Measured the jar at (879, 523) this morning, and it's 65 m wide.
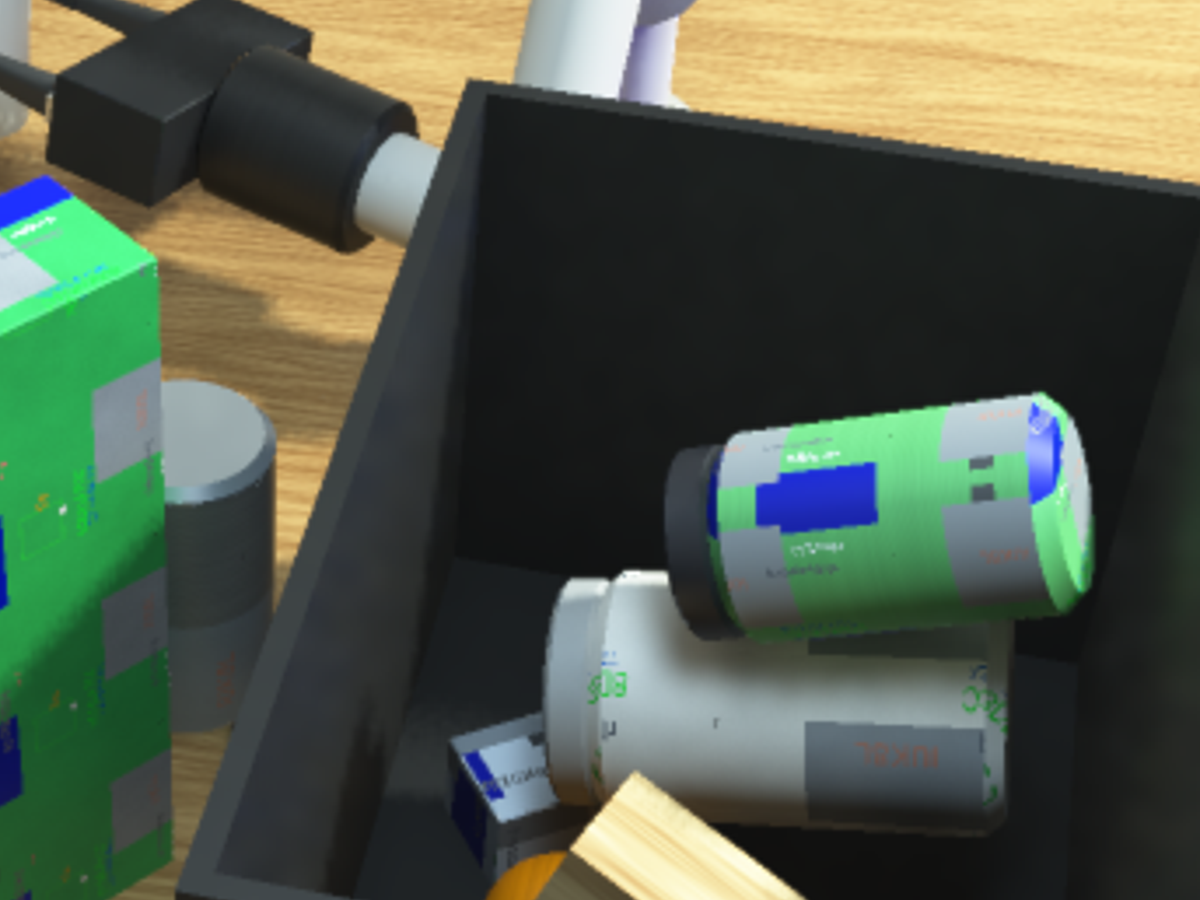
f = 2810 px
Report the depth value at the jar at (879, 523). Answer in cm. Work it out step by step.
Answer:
65 m can't be right, so I'll go by the picture.
True size: about 6.5 cm
Endpoints: (866, 418), (887, 631)
Size in the image = sqrt((887 - 866)^2 + (631 - 418)^2) = 214 px
Depth = focal length * true size / size in the image = 2810 * 6.5 / 214 = 85.4 cm
